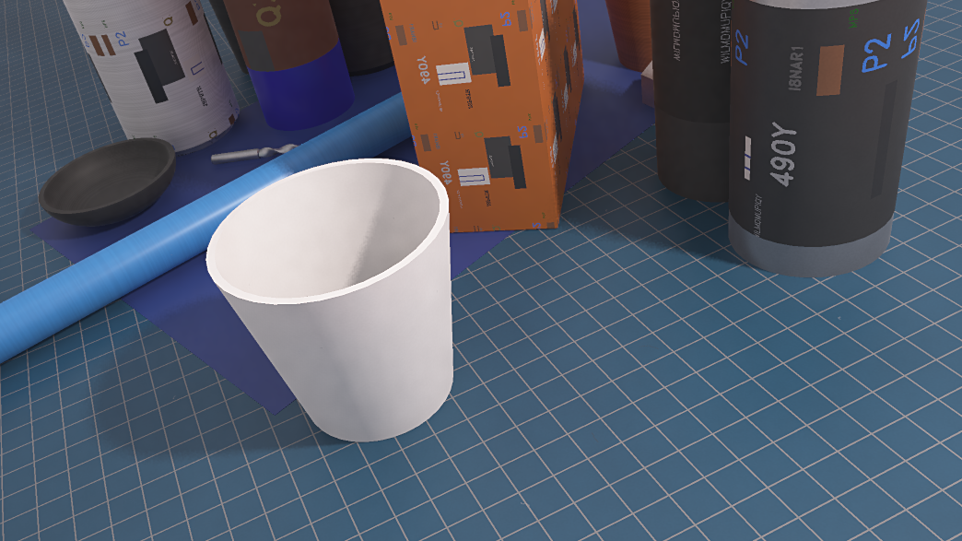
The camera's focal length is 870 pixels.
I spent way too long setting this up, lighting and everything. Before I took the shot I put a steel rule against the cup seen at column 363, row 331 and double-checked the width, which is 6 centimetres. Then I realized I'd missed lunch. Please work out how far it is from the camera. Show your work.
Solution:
True size = 6.0 cm (as stated)
Opposite edges: (230, 304), (451, 298)
Size in the image = sqrt((451 - 230)**2 + (304 - 298)**2) = 221 px
Depth = focal length * true size / size in the image = 870 * 6.0 / 221 = 23.6 cm
